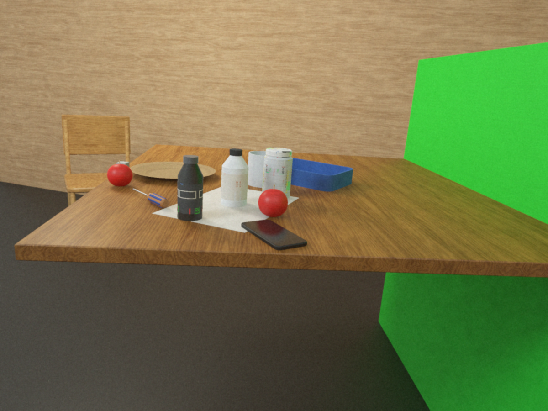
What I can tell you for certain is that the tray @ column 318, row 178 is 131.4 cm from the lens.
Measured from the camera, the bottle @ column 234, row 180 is 105.6 cm away.
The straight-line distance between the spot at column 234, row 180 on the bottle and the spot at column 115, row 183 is 36.2 cm.
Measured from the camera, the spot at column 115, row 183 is 117.2 cm away.
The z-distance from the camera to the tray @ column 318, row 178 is 131.4 cm.
